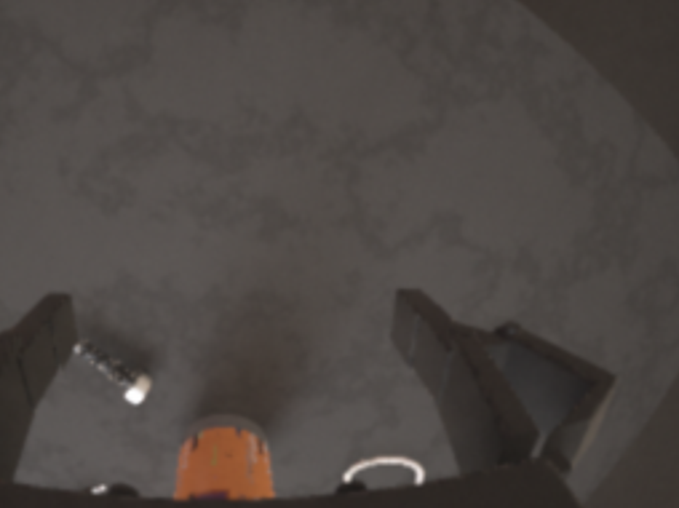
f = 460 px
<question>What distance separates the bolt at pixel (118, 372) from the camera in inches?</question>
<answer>around 10 in</answer>
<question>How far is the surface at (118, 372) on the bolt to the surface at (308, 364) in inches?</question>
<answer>around 4.9 in</answer>
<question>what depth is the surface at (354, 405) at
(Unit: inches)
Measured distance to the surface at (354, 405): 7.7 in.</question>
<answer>7.7 in</answer>
